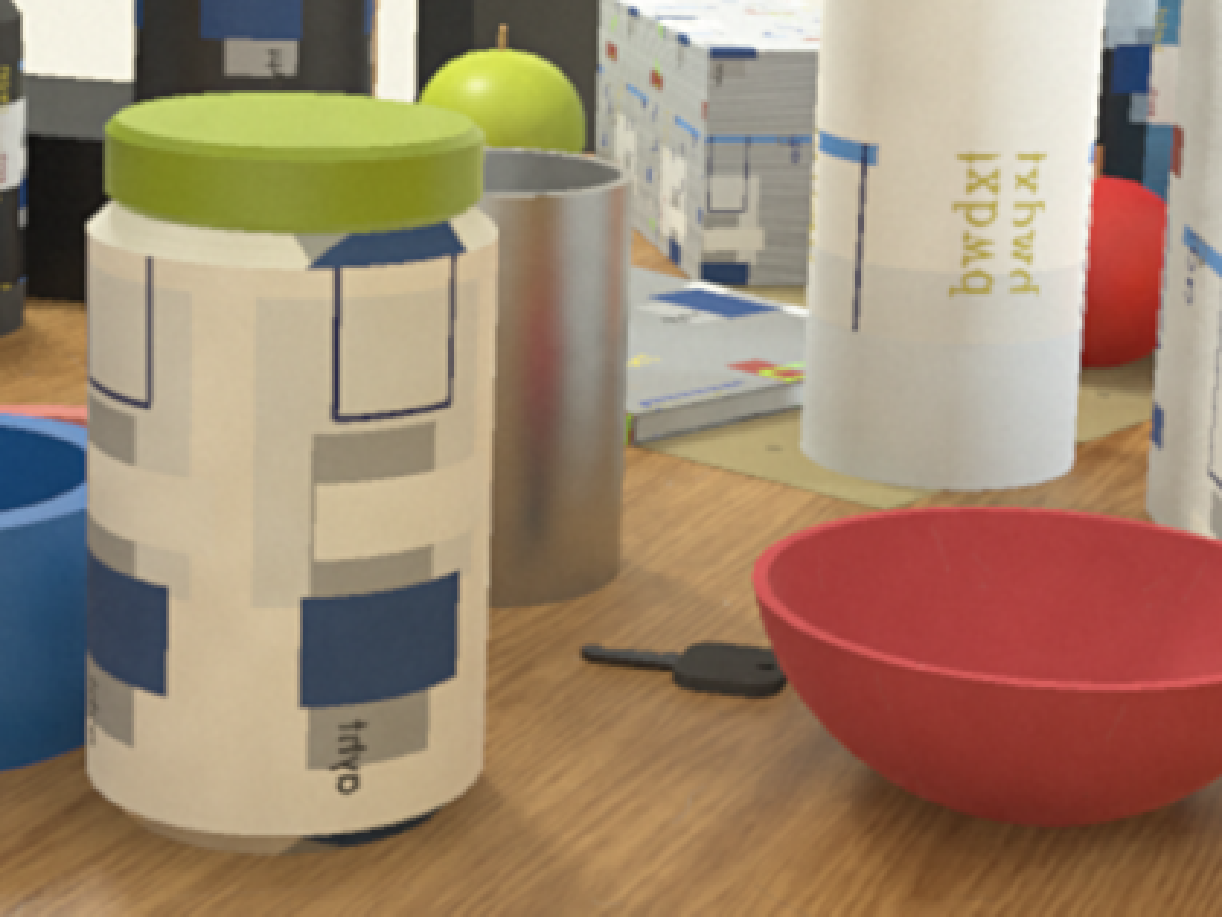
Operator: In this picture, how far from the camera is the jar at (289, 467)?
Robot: 48.3 centimetres.
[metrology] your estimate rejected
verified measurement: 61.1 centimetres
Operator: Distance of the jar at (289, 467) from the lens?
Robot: 61.1 centimetres.
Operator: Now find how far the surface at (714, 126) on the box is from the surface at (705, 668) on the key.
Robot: 51.2 centimetres.
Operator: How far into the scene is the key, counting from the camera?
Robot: 75.6 centimetres.
